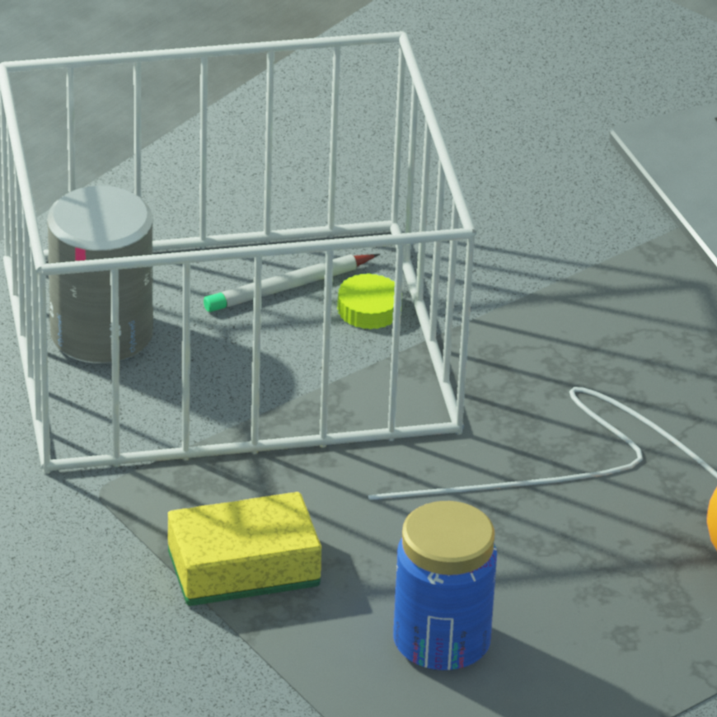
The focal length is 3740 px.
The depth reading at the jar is 2.38 m.
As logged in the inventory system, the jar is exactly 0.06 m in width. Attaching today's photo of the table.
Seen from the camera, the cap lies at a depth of 2.58 m.
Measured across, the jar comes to 0.06 m.
